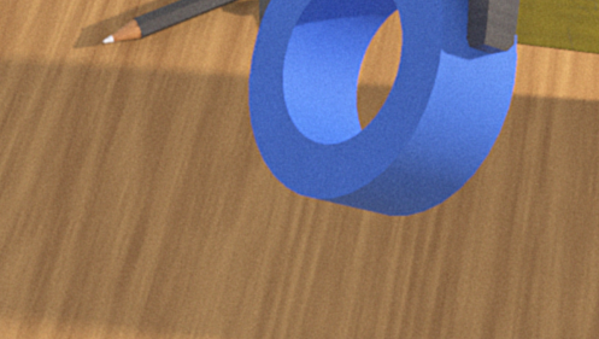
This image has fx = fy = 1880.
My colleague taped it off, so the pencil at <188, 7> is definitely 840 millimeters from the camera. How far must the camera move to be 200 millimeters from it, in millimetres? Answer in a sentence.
Going by the figure you gave, it's 640 millimeters.
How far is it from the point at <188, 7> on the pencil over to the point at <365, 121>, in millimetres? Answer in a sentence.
From the point at <188, 7> on the pencil to the point at <365, 121> it is 100 millimeters.
